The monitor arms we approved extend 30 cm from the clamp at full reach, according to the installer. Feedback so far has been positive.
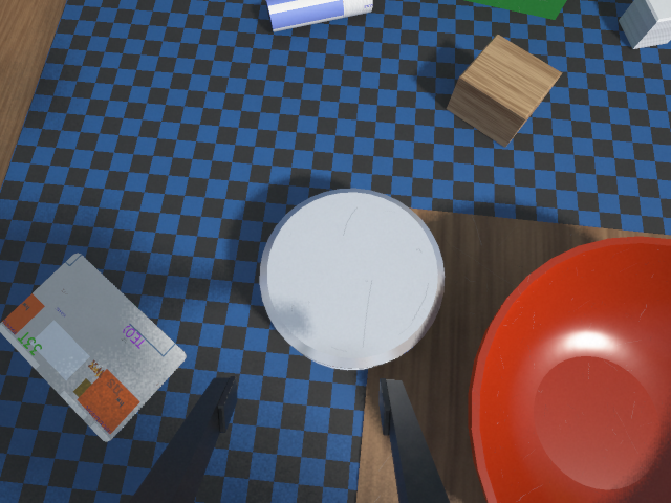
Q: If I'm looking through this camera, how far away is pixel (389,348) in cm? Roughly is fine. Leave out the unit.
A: 18
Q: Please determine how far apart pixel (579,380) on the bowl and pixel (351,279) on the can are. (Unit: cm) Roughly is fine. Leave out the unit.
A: 12
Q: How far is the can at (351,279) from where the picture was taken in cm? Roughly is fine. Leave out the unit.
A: 19
